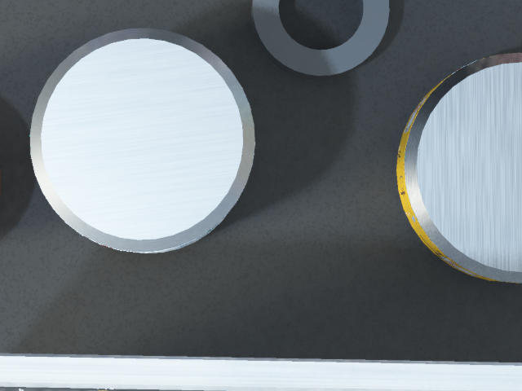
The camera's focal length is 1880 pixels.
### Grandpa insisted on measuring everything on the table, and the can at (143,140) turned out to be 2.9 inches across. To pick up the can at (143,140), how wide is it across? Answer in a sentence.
The answer is 2.9 inches.

